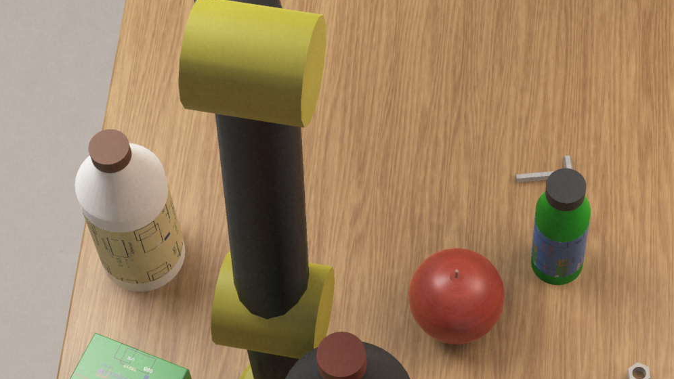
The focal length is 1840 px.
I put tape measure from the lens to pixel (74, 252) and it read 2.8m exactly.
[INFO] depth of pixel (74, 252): 2.8m
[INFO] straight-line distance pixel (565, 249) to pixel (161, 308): 0.41m
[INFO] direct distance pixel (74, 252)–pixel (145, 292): 0.96m
